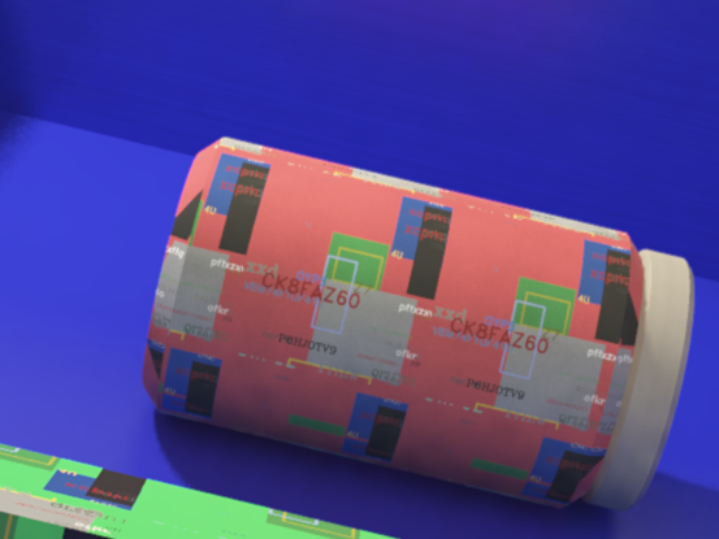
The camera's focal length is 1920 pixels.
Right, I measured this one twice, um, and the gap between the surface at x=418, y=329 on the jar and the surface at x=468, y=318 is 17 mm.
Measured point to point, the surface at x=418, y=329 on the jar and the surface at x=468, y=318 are 17 mm apart.
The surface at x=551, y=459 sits 639 mm from the camera.
